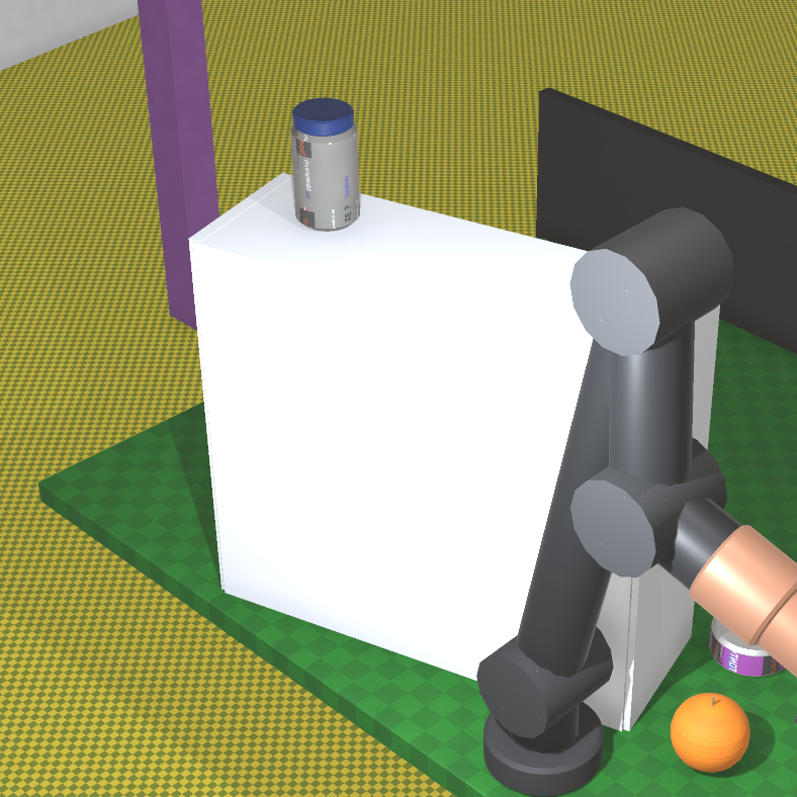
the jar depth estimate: 167 cm
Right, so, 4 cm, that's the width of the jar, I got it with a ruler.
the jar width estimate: 4 cm
